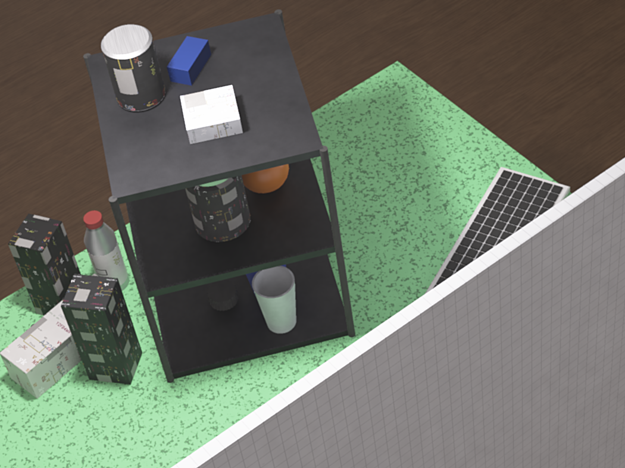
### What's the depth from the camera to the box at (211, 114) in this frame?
2.06m

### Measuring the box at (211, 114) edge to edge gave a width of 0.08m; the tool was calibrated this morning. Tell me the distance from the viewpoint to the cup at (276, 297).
2.4m

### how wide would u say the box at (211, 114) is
0.08m

